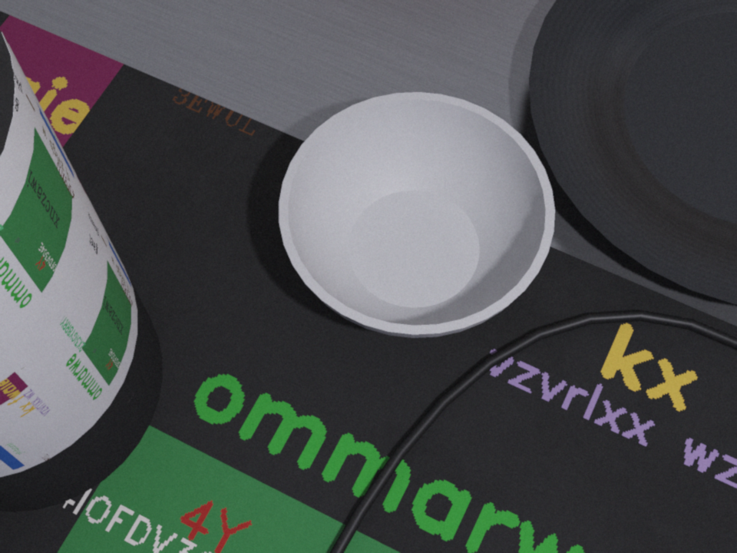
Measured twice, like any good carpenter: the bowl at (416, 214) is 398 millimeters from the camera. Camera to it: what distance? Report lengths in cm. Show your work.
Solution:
Depth ≈ 39.8 cm (from the question)
Answer: 39.8 cm
